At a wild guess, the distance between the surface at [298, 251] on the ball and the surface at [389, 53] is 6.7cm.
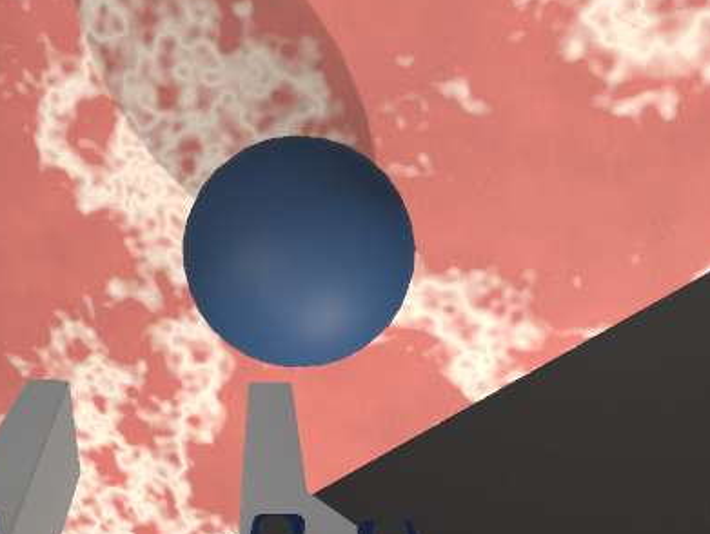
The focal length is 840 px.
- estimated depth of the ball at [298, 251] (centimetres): 21
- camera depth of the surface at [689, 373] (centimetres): 118.8
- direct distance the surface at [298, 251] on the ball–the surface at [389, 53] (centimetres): 7.6
